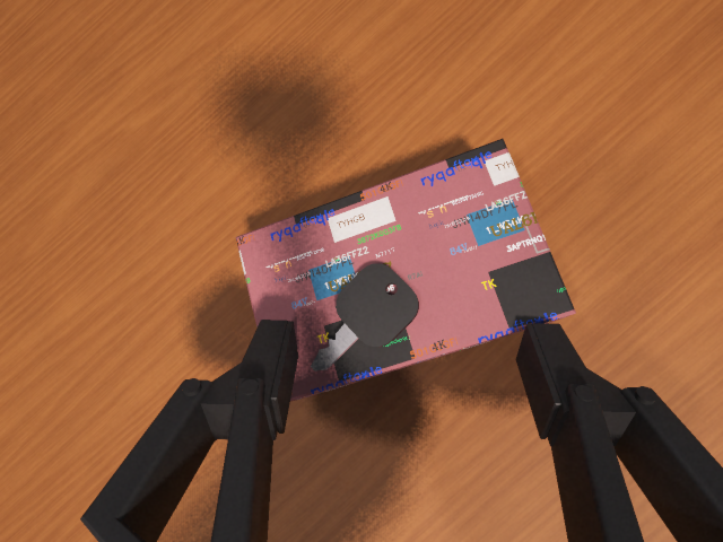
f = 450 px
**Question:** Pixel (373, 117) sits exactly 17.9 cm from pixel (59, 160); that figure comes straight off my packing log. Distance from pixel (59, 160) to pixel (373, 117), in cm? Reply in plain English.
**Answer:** Going straight from pixel (373, 117) to pixel (59, 160) covers 17.9 cm.

